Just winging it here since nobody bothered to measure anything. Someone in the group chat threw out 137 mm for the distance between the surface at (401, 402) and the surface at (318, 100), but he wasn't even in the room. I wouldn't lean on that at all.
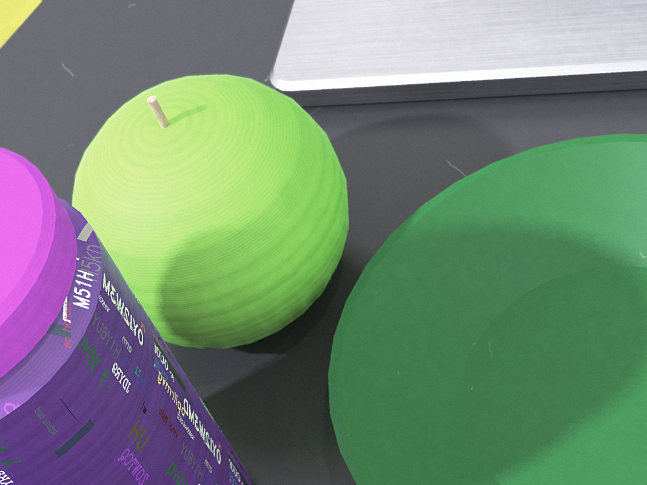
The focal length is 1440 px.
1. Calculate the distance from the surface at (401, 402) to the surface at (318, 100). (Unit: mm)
Around 135 mm, point to point.
